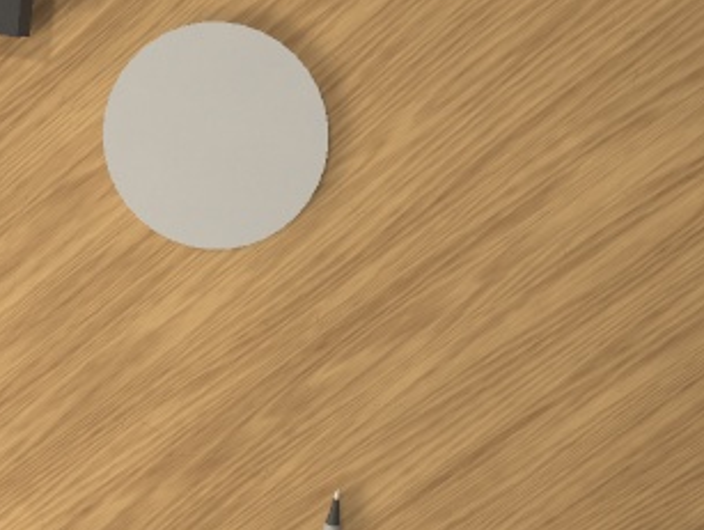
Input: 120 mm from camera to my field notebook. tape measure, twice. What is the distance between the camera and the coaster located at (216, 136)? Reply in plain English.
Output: Roughly 385 mm.
